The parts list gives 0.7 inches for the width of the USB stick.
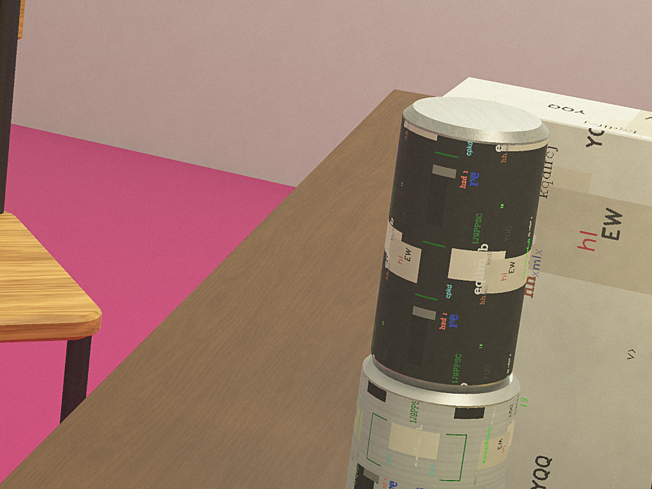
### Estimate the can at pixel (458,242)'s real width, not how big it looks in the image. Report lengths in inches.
2.5

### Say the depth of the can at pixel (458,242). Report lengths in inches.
36.8

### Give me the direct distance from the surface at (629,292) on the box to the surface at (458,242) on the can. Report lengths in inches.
6.6

